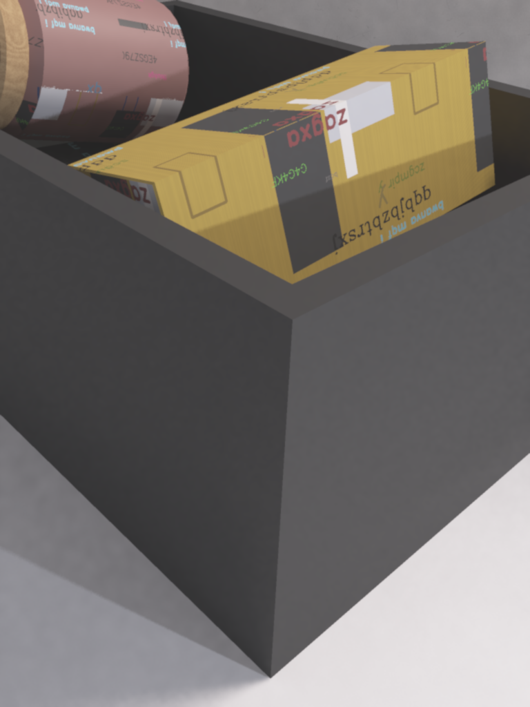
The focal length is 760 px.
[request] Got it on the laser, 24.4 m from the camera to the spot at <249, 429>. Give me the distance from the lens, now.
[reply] I think there's been a mix-up: it looks like 24.4 cm, not 24.4 m.
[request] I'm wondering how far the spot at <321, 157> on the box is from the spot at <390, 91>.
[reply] Around 4.8 cm.
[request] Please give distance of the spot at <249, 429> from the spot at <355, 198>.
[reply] I get 14 cm.
